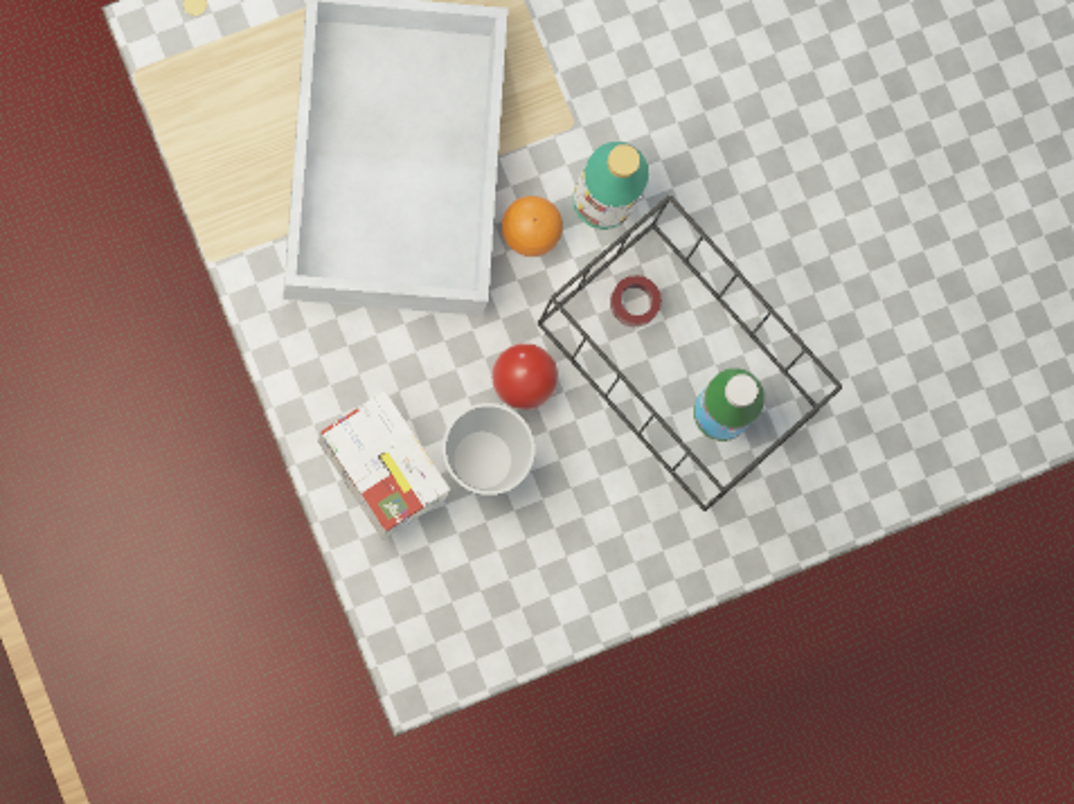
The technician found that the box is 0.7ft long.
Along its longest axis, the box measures 0.7ft.
